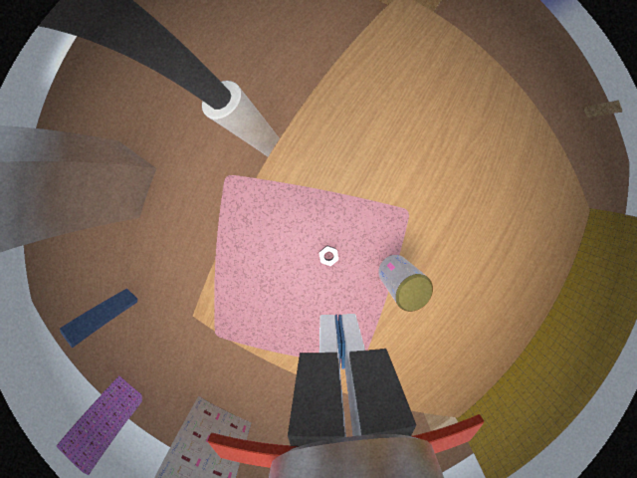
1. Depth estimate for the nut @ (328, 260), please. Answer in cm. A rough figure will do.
42
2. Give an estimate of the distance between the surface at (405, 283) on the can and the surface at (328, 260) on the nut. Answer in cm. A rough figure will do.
16
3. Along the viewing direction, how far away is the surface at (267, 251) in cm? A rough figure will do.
43
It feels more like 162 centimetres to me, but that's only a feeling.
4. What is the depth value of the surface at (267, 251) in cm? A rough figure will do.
43
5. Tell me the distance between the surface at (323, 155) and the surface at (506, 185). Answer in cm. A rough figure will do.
45
